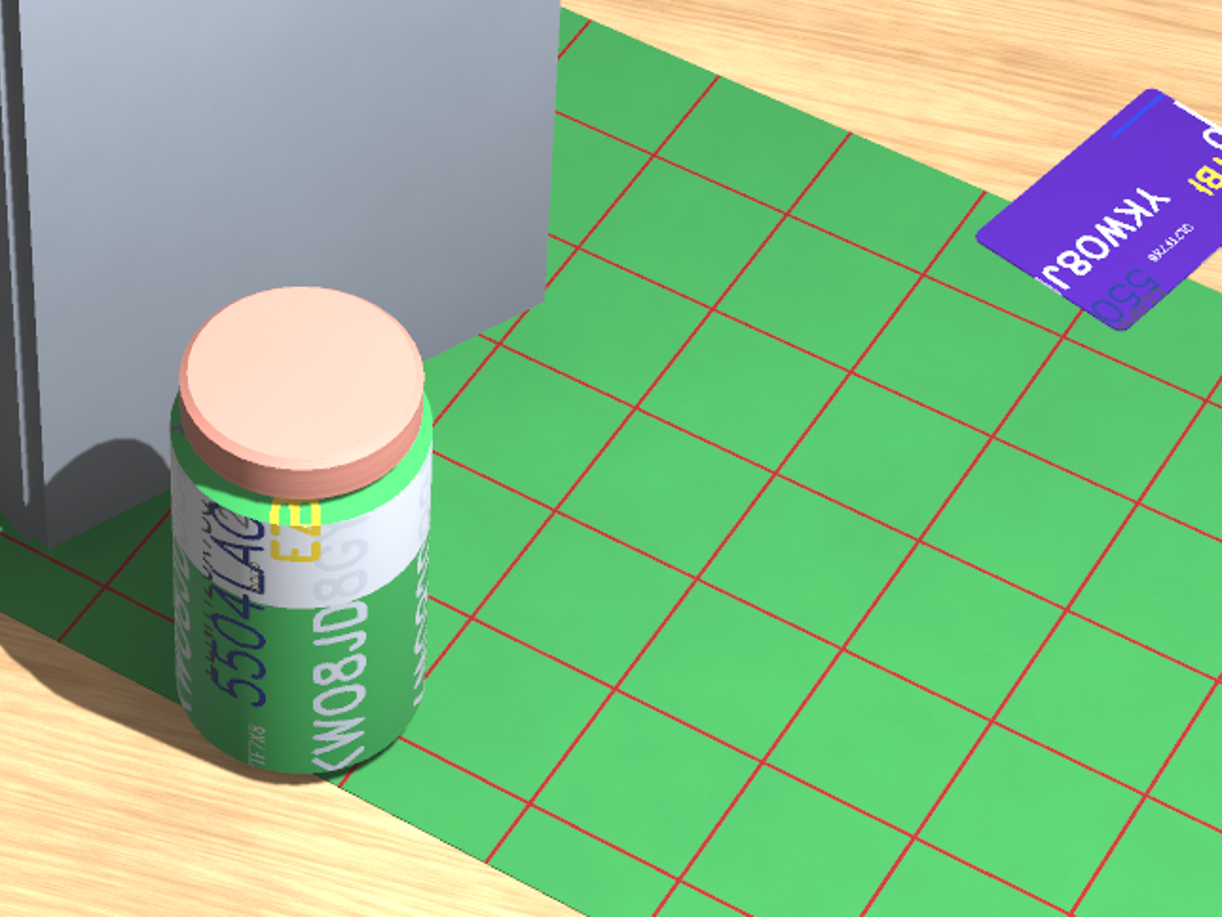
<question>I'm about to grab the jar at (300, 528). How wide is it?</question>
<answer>6.4 cm</answer>
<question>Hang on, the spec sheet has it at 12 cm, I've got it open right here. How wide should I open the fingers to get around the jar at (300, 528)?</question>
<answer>12 cm</answer>
